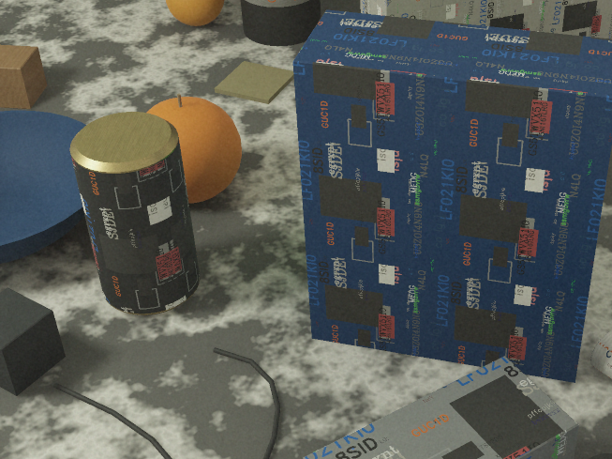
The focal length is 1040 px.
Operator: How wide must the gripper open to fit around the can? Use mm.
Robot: I'd estimate 64 mm.
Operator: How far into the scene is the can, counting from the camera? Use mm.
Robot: I'd say 637 mm.
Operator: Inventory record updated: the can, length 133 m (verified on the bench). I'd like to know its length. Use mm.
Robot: That 133 m doesn't fit this picture. I'd estimate 133 mm.
